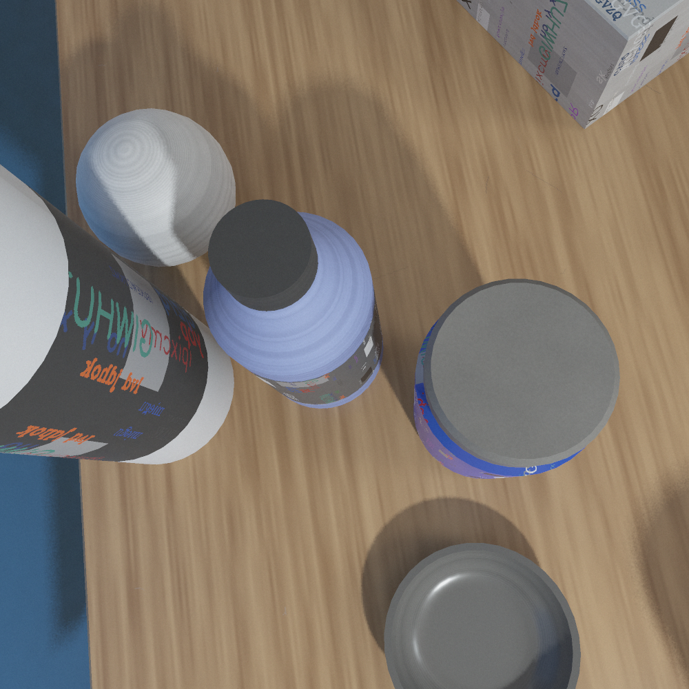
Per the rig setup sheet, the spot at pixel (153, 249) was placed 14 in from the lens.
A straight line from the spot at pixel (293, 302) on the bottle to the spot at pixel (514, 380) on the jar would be 3.6 in long.
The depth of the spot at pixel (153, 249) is 14 in.
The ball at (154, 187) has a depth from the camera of 13.2 in.
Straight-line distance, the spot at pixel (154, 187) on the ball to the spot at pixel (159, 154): 0.7 in.
